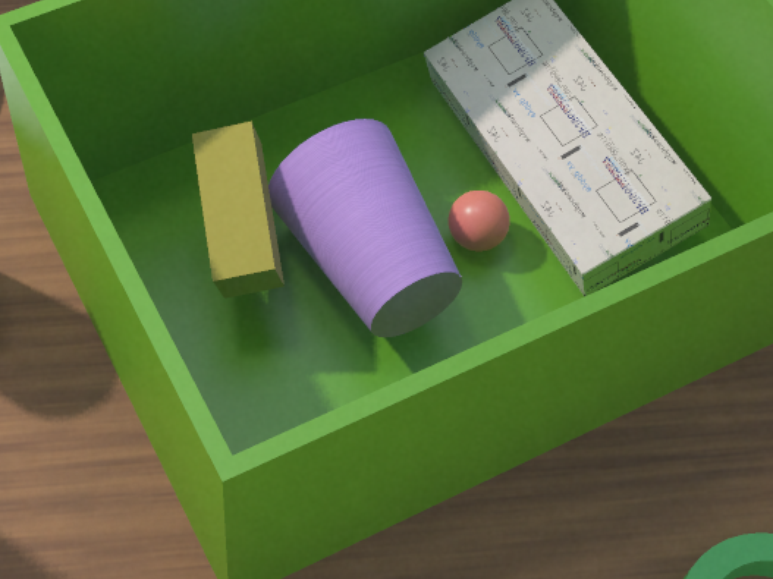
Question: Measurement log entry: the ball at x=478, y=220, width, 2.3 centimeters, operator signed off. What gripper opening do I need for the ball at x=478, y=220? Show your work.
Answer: True size ≈ 2.3 cm (as stated)
No estimate is needed, so the answer is 2.3 cm.
